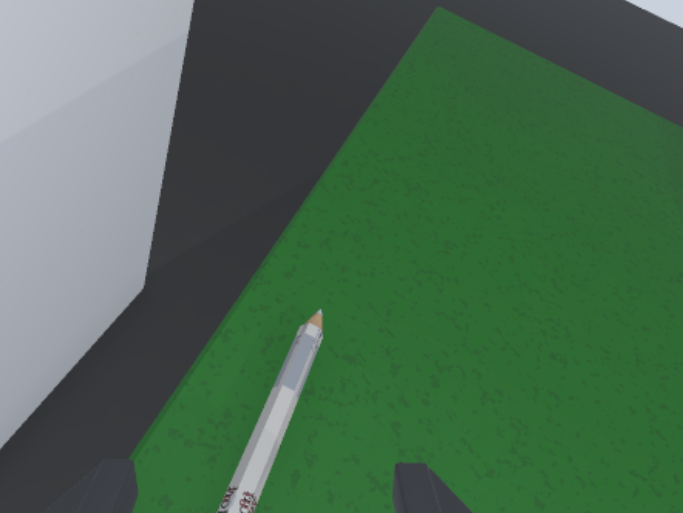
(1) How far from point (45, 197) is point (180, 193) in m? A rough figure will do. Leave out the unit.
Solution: 0.61
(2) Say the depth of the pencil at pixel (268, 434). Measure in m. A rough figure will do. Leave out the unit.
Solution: 0.15
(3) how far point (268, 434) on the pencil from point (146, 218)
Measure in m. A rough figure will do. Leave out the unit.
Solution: 0.65
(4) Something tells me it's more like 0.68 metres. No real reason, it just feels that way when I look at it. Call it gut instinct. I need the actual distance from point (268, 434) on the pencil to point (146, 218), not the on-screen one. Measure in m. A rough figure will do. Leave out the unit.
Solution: 0.65
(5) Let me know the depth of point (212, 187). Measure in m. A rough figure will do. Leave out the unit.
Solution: 1.12
